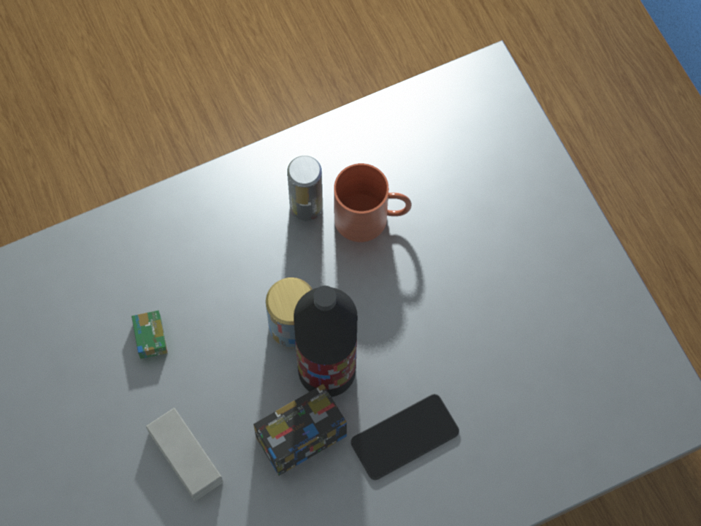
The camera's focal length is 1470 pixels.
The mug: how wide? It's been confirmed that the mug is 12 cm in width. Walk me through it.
Physical size = 12.0 cm, as given
Answer: 12.0 cm
